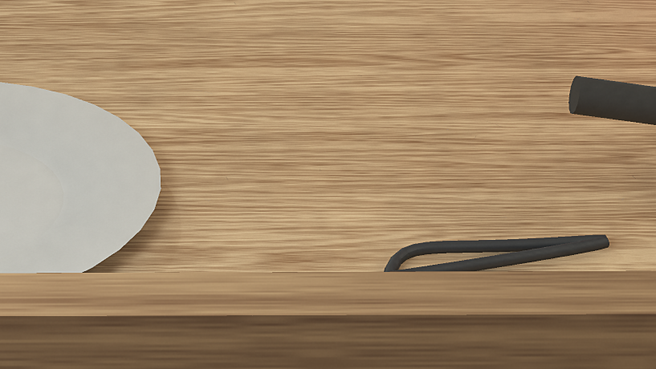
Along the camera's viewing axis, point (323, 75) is 1.483 meters out.
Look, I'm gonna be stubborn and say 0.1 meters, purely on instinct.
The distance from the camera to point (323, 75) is 1.483 meters.
